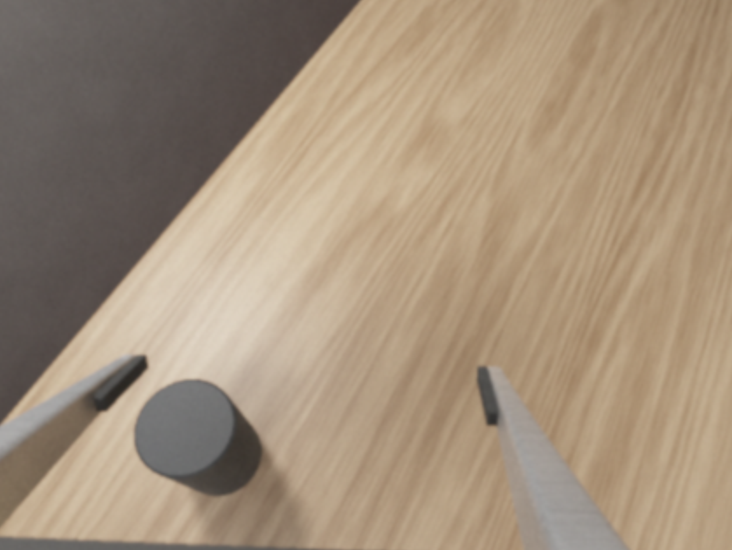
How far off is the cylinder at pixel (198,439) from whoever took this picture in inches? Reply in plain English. Roughly 8.7in.
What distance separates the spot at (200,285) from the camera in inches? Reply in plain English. The camera is 13in from the spot at (200,285).
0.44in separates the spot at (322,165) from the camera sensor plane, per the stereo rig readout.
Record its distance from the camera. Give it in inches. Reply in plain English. 0.44in can't be right. It looks like about 14.7in.
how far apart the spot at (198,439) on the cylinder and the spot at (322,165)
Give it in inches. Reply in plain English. Estimated: 8.2in.
